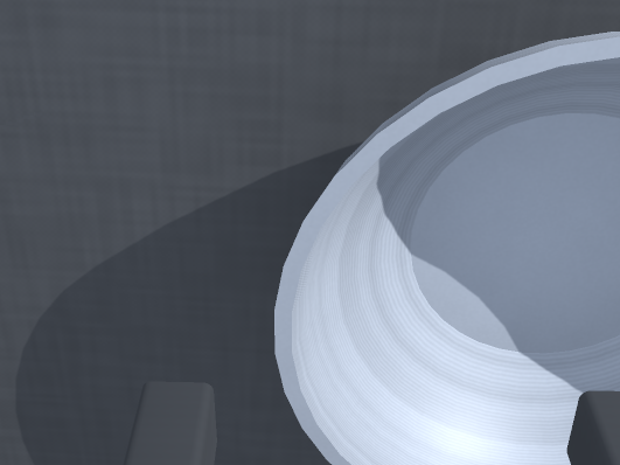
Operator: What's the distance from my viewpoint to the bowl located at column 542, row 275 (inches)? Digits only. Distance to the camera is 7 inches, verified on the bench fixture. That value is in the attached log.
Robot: 7
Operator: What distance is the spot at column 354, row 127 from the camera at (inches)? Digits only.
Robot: 6.5
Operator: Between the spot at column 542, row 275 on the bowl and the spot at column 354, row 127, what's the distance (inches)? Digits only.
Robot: 2
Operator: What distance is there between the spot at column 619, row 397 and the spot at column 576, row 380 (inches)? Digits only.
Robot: 3.6
